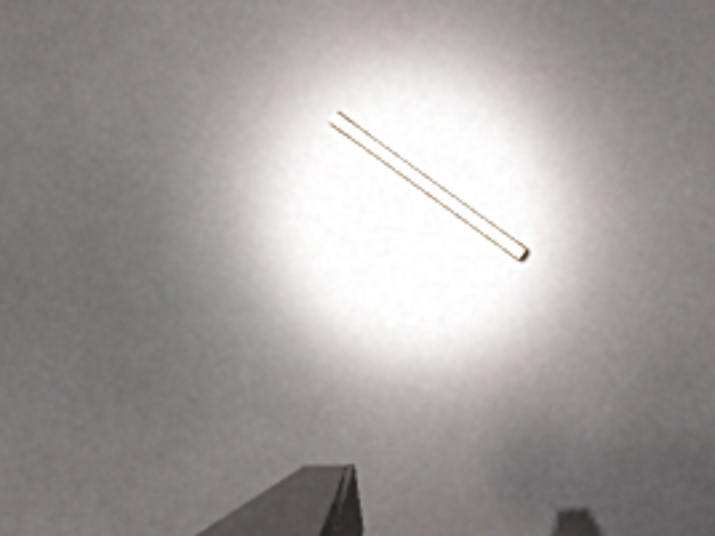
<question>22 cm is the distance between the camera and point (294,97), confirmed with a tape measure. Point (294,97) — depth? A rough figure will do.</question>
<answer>From what you told me, 22 cm.</answer>
